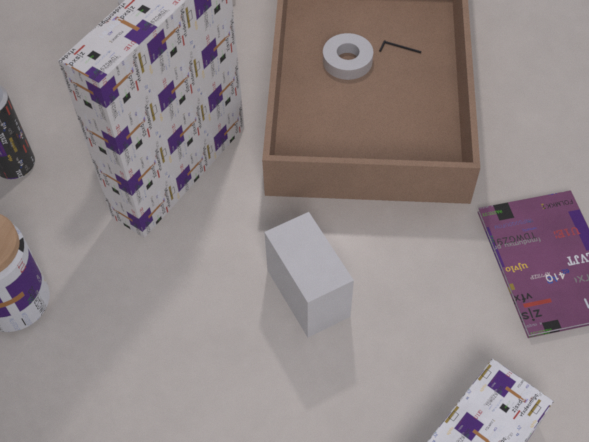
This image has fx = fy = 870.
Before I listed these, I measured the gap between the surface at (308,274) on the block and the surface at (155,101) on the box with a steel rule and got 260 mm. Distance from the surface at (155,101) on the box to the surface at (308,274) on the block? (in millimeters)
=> 260 mm
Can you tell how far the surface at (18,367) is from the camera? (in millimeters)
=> 1021 mm
